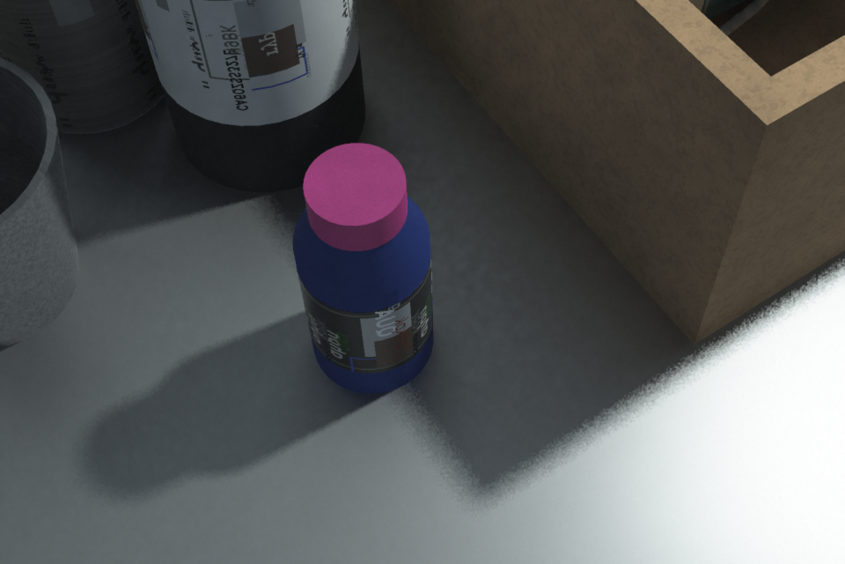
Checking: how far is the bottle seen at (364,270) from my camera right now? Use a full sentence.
In camera coordinates, the bottle seen at (364,270) has a depth of 14.3 inches.
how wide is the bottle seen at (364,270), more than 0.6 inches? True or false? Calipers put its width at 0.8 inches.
true
